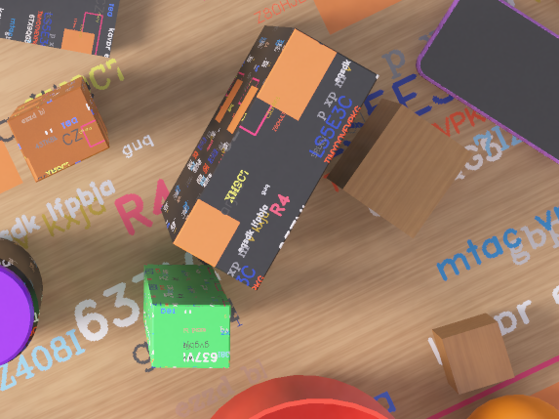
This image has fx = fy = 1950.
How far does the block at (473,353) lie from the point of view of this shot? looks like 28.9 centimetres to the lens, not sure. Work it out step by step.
Real size ≈ 4.3 cm
Endpoints: (441, 363), (503, 344)
Size in the image = √((503 − 441)² + (363 − 344)²) = 65 px
Depth = focal length × real size ÷ size in the image = 1950 × 4.3 ÷ 65 = 129.0 cm
